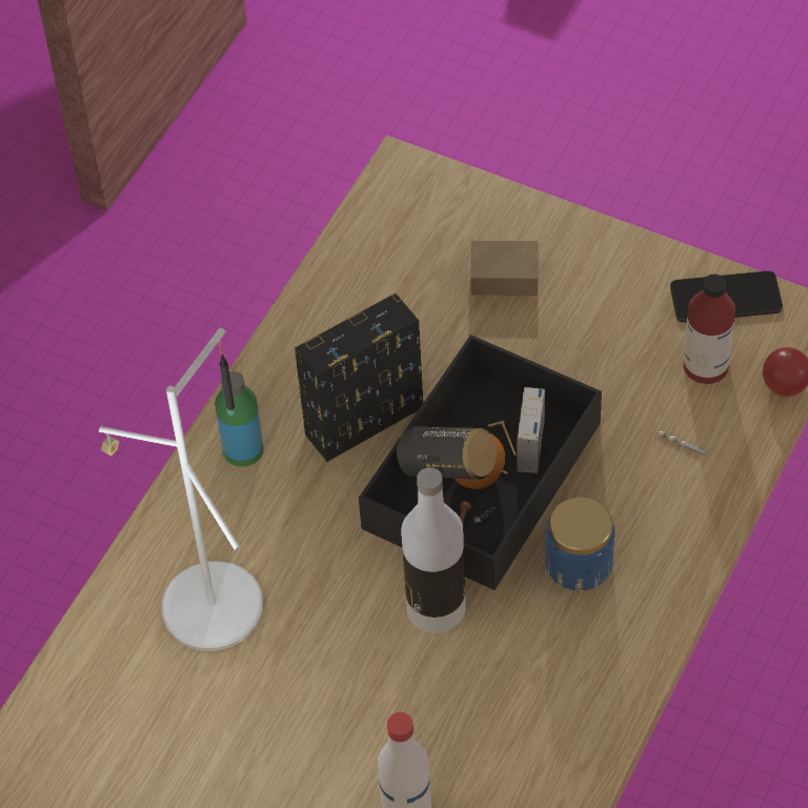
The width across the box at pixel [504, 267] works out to 0.09 m.
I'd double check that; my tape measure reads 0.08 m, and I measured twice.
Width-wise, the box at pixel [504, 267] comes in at 0.08 m.
